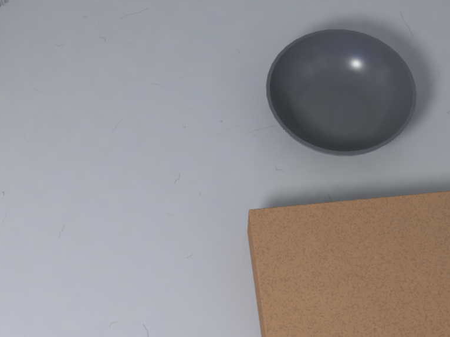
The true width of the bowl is 124 millimeters.
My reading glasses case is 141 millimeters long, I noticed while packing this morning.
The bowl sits 941 millimeters from the camera.
